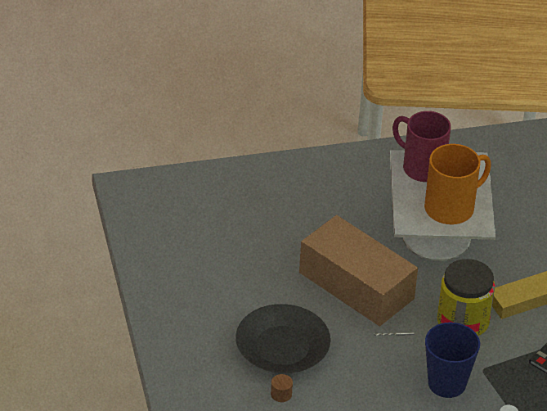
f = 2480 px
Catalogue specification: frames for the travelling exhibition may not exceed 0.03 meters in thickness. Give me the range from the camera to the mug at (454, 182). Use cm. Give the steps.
Physical size: about 13.5 cm
Opposite edges: (436, 221), (467, 147)
Size in pixels = sqrt((467 - 436)^2 + (221 - 147)^2) = 80 px
Distance = focal length * physical size / size in pixels = 2480 * 13.5 / 80 = 418.5 cm
